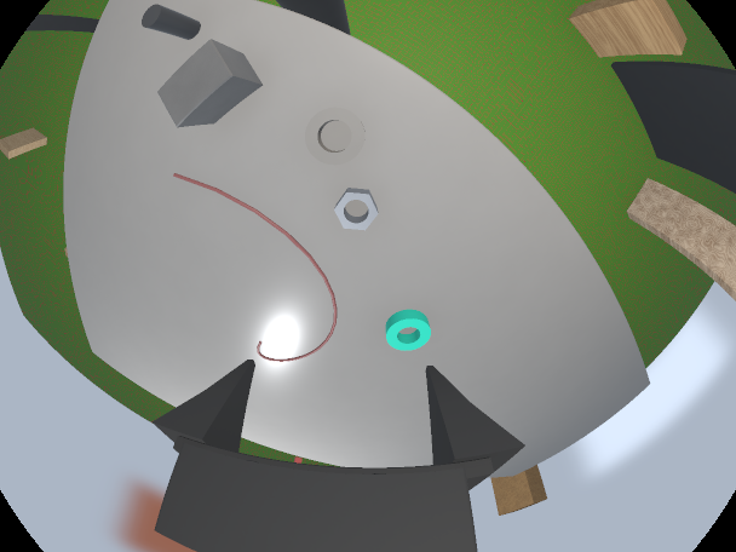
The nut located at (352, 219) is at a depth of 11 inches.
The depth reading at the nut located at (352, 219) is 11 inches.
